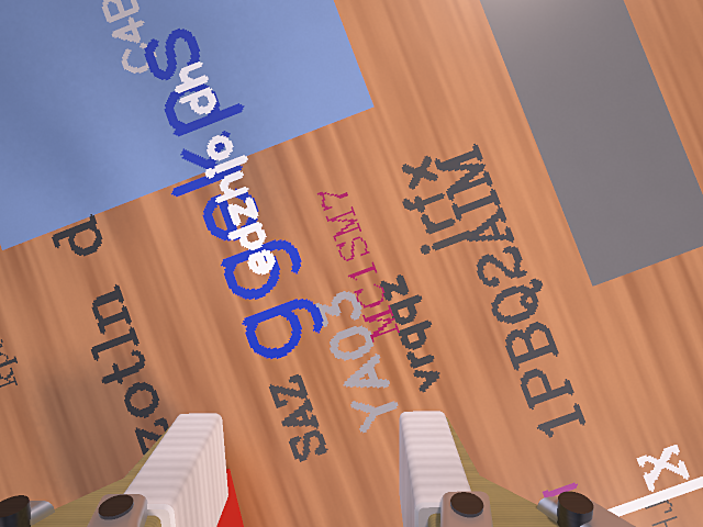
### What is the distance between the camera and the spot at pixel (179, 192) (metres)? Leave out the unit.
0.157

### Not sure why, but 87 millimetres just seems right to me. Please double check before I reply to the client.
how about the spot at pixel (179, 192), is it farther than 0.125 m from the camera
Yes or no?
Yes

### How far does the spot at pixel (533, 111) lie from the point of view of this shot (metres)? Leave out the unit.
0.152

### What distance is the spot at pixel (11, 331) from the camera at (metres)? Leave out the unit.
0.158

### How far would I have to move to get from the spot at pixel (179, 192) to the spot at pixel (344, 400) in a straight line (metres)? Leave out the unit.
0.085

